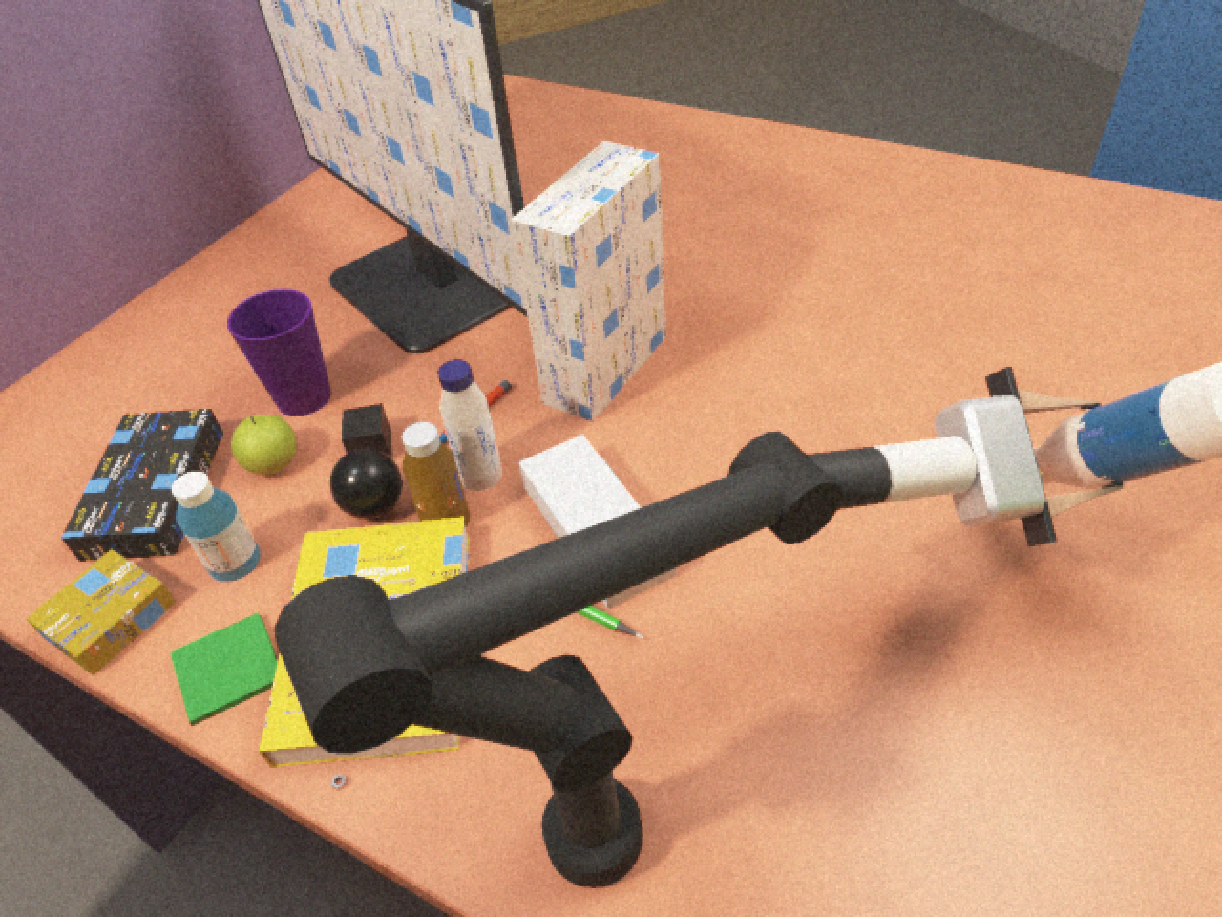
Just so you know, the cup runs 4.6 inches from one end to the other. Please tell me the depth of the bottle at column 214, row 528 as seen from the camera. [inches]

It's 28.3 inches away.

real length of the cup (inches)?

No need to estimate: it's 4.6 inches.

